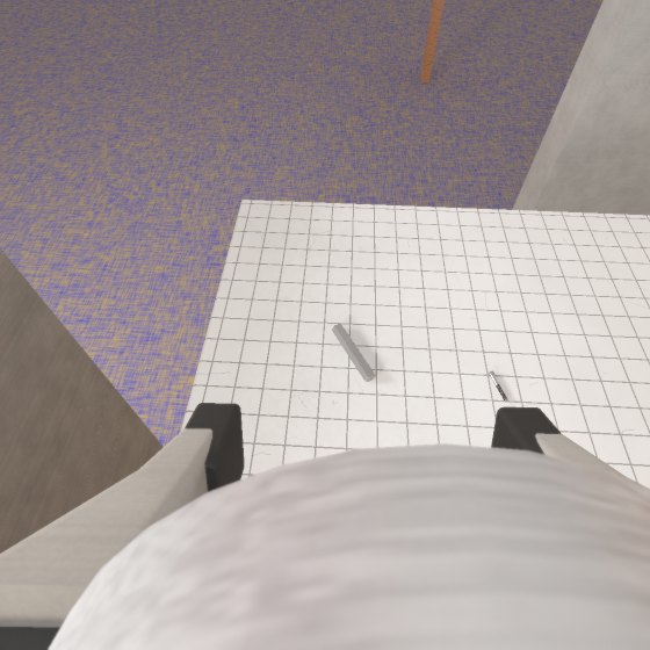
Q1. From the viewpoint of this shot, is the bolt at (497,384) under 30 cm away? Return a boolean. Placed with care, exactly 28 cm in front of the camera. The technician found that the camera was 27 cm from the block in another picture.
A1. true

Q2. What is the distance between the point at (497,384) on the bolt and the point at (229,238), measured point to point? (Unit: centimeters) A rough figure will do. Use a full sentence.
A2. The direct distance between the point at (497,384) on the bolt and the point at (229,238) works out to 143 cm.

